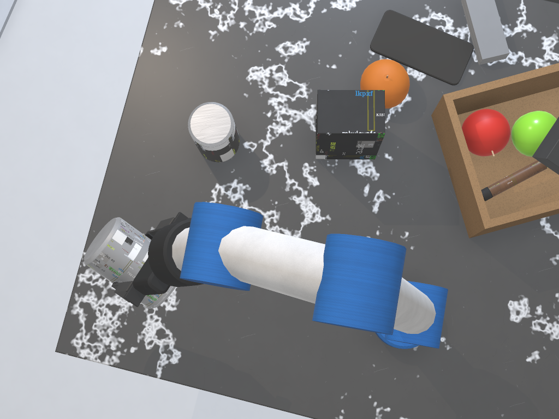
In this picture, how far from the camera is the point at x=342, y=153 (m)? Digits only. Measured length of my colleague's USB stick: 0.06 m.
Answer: 1.33
